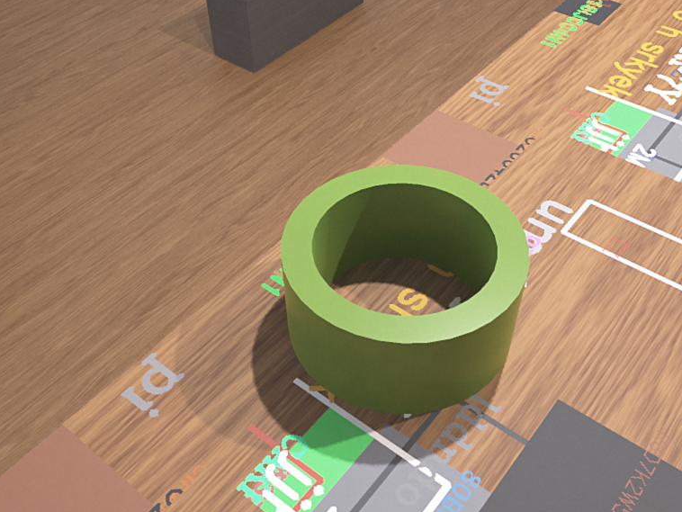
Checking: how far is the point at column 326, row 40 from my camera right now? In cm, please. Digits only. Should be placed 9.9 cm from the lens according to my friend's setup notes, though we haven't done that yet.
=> 216.3
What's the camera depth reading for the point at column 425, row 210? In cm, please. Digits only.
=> 34.6
